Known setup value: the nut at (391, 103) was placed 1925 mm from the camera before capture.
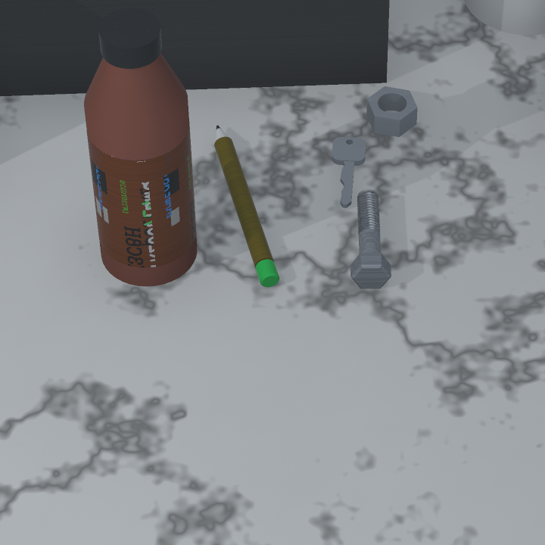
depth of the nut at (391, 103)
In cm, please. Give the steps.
Depth ≈ 192.5 cm, as given
No estimate is needed, so the answer is 192.5 cm.
